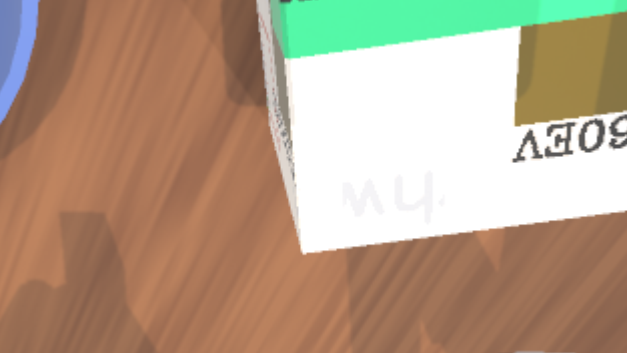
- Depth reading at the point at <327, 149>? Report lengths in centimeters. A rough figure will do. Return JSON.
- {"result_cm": 13}
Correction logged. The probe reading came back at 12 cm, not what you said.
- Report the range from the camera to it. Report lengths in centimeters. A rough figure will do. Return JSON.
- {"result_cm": 12}
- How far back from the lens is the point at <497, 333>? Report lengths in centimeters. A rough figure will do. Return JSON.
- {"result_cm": 22}
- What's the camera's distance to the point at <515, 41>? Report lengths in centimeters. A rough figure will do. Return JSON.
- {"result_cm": 12}
